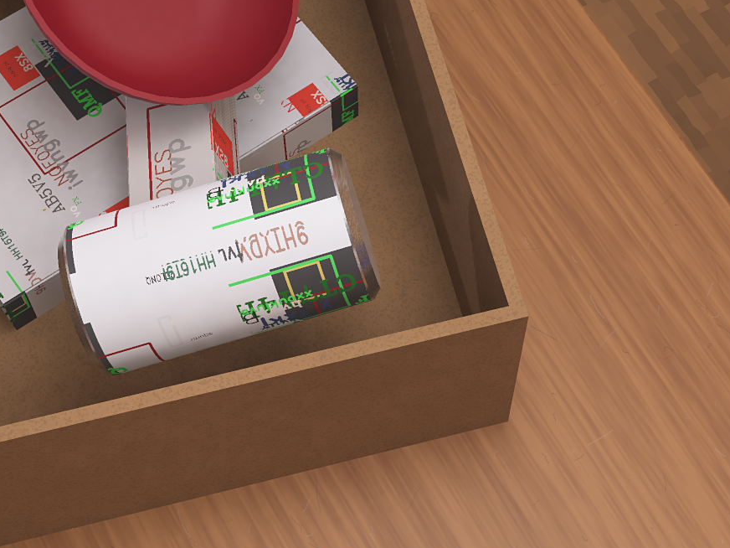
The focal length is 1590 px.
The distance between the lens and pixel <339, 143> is 83 cm.
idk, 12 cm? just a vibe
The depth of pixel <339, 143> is 83 cm.
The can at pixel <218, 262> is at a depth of 64 cm.
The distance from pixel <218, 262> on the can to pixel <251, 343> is 15 cm.
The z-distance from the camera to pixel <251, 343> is 78 cm.
